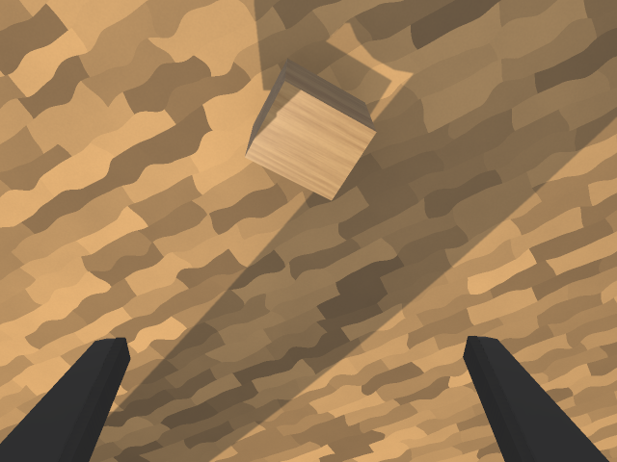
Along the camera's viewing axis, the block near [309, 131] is 161 millimetres out.
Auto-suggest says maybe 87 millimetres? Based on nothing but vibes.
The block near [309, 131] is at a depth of 161 millimetres.
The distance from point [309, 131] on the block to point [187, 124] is 60 millimetres.
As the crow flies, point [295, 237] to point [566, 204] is 121 millimetres.
